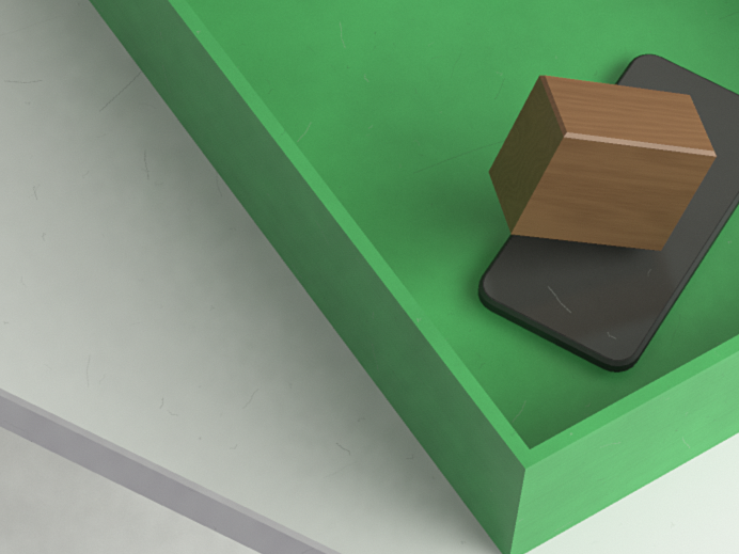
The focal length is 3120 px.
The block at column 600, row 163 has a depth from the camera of 4.1 ft.
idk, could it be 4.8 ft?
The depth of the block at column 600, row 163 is 4.1 ft.
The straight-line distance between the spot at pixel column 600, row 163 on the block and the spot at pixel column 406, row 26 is 0.5 ft.
